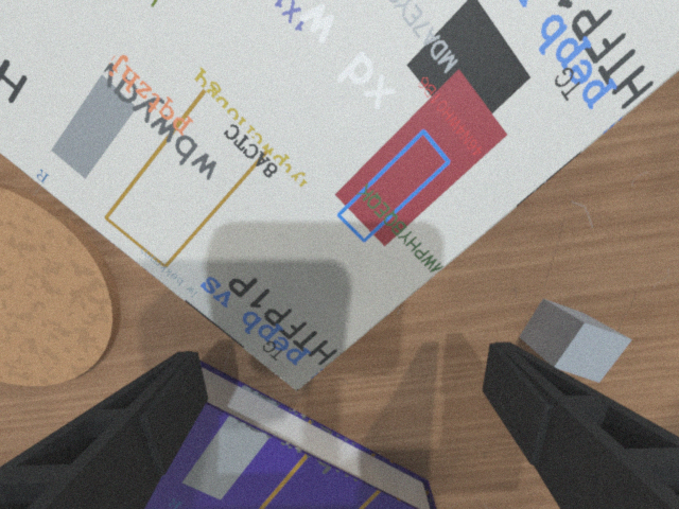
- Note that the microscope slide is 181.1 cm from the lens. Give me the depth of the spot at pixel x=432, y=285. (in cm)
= 10.4
